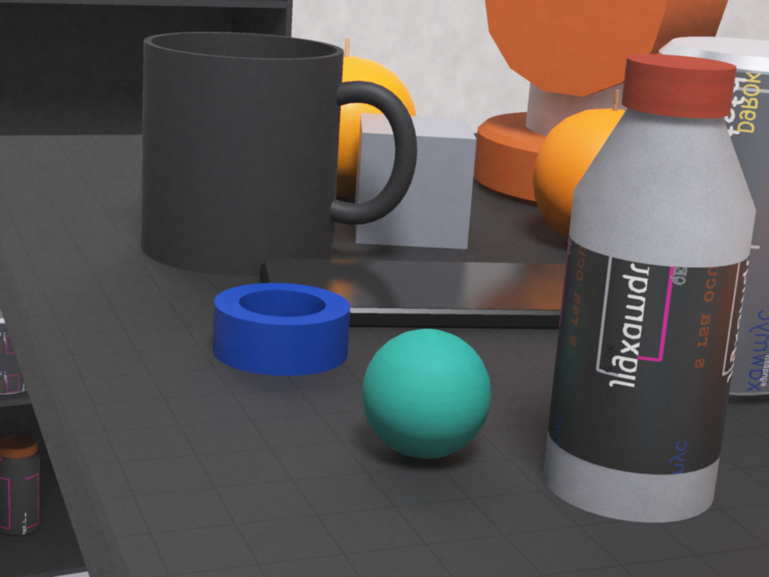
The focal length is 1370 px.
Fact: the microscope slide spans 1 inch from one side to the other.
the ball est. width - 1.5 inches
